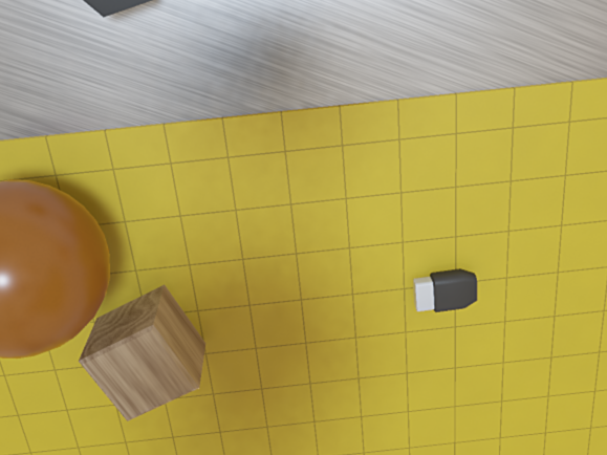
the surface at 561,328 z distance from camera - 0.315m
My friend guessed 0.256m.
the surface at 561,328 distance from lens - 0.315m
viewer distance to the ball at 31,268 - 0.222m
